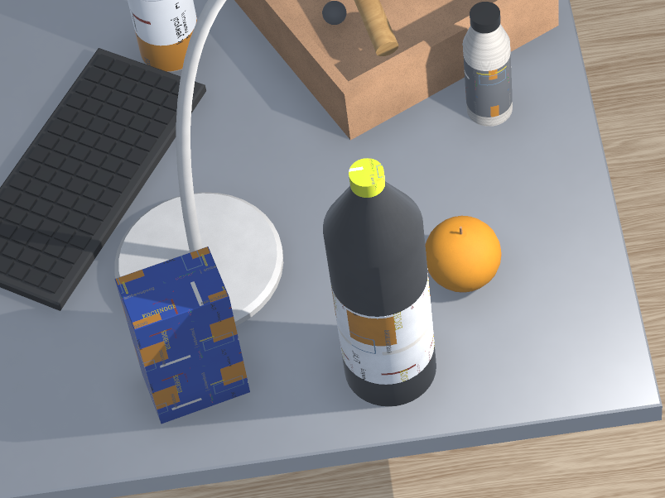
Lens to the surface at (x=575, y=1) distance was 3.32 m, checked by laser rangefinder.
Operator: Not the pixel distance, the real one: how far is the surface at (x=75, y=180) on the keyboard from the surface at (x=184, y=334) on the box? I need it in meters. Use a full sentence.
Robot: The straight-line distance between the surface at (x=75, y=180) on the keyboard and the surface at (x=184, y=334) on the box is 0.32 m.
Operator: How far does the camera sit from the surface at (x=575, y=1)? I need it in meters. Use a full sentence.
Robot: The distance from the camera to the surface at (x=575, y=1) is 3.32 m.
